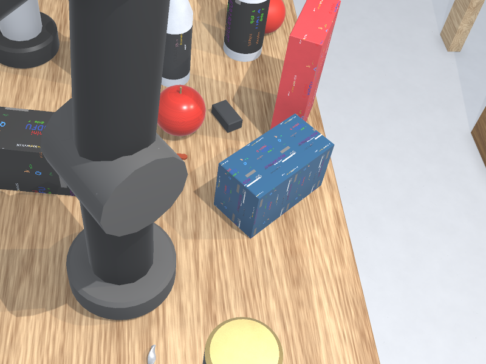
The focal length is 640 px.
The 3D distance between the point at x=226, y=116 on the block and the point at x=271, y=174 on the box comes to 0.164 m.
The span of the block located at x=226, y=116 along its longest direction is 0.045 m.
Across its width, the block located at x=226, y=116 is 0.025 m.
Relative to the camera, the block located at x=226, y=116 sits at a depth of 0.832 m.
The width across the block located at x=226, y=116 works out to 0.025 m.
